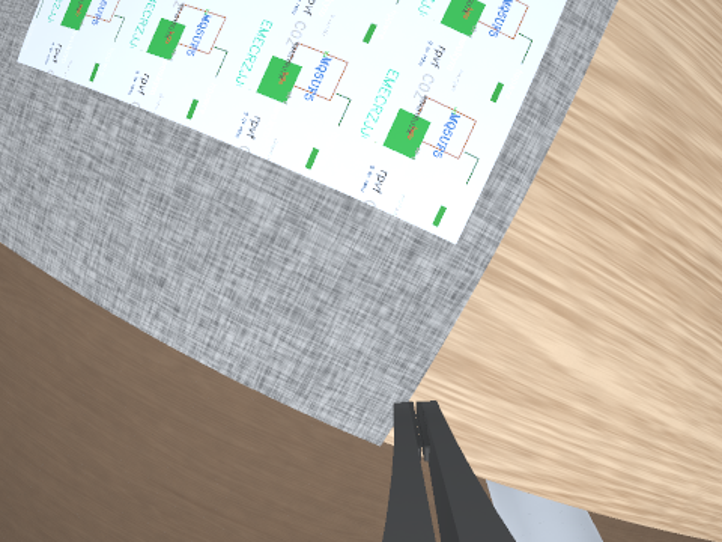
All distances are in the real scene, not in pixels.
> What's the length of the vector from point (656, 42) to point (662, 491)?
Looks like 312 mm.
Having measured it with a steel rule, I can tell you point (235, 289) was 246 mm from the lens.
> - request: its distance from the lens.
You said it's 246 mm.
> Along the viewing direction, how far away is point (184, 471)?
That's 1159 mm.
